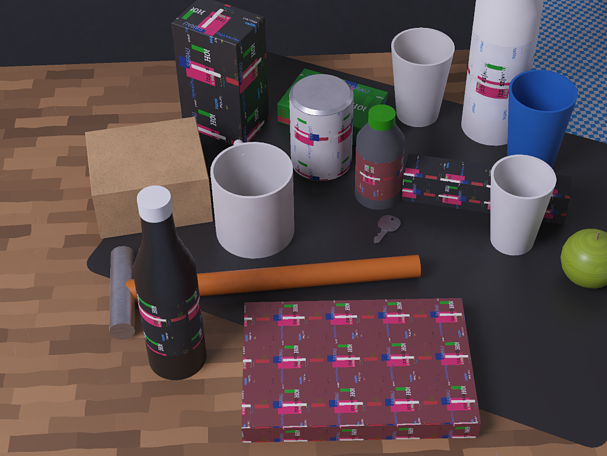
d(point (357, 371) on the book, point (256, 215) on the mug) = 210 mm
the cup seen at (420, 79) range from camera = 1332 mm
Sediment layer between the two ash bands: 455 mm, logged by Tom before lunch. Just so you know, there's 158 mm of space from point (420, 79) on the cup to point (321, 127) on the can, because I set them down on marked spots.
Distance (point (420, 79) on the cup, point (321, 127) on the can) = 158 mm
